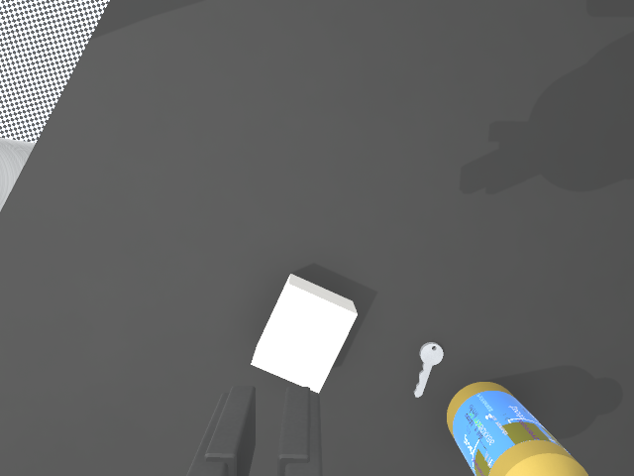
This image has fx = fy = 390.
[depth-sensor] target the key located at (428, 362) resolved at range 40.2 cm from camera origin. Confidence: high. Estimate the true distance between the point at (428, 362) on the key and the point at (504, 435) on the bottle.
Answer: 9.3 cm
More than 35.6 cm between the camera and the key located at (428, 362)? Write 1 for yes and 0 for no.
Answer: 1
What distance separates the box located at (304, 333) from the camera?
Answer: Depth: 35.5 cm.
